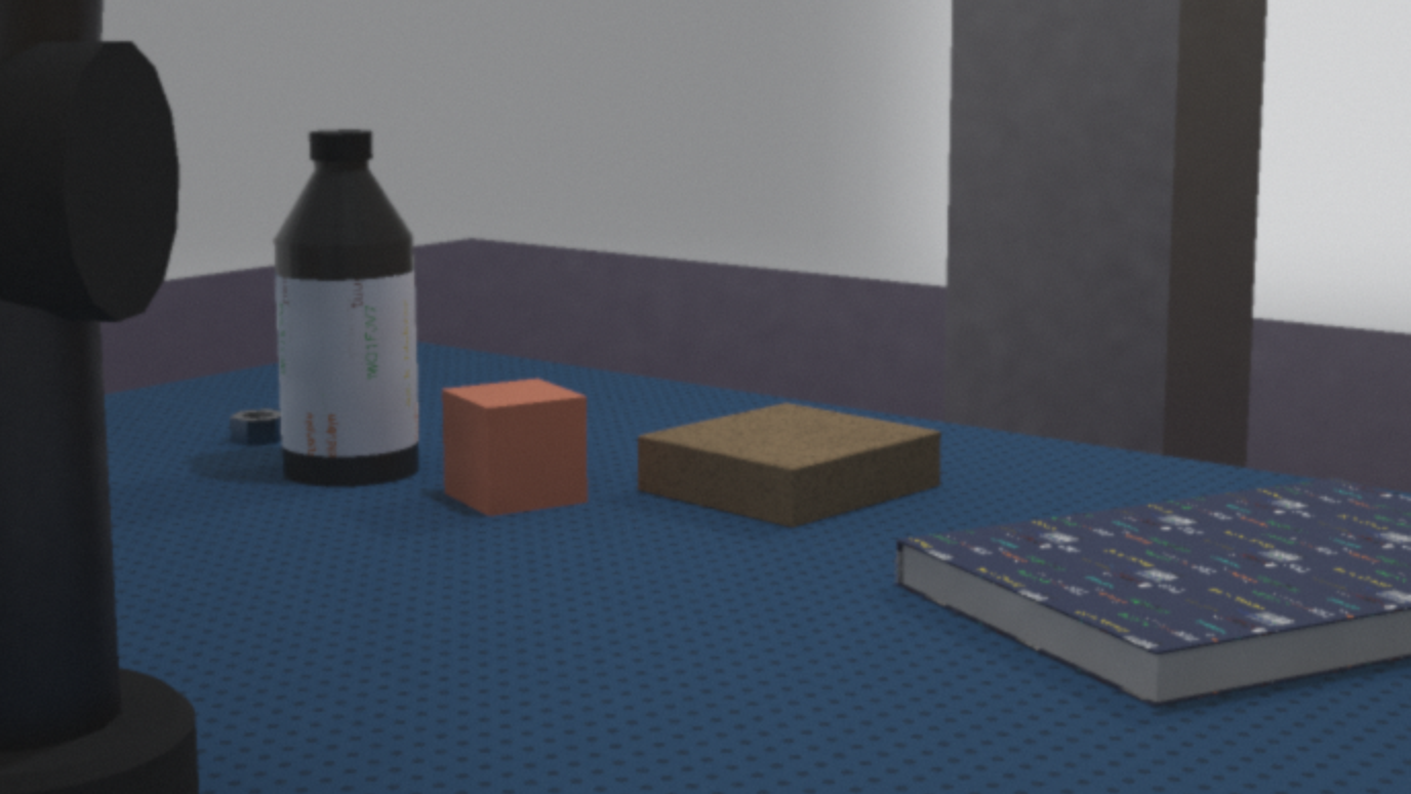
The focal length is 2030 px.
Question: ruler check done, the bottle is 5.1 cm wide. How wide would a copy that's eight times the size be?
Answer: 40.8 cm

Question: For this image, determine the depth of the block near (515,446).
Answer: about 71.4 cm

